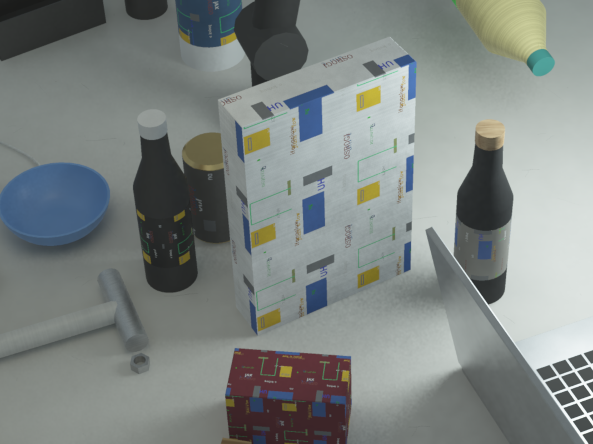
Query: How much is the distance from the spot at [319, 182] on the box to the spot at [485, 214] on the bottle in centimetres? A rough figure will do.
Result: 18 centimetres
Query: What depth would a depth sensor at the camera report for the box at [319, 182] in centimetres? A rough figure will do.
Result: 150 centimetres
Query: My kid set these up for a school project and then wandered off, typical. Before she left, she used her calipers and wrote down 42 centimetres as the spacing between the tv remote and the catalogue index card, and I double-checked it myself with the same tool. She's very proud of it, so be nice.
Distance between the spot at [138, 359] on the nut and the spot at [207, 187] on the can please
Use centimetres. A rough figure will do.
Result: 21 centimetres
